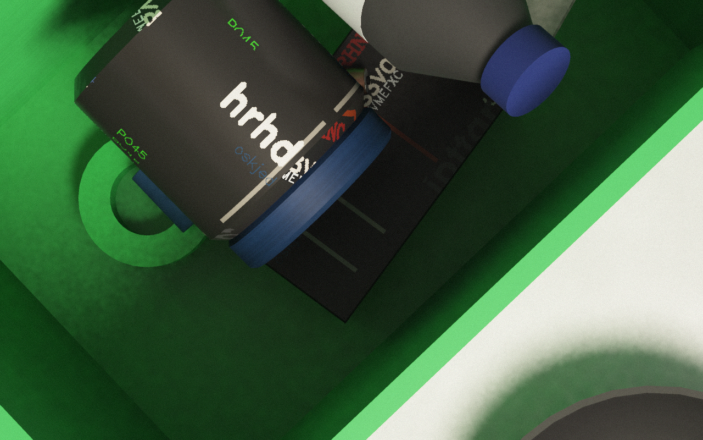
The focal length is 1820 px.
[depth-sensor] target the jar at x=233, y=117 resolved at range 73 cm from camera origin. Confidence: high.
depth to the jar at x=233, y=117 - 73 cm
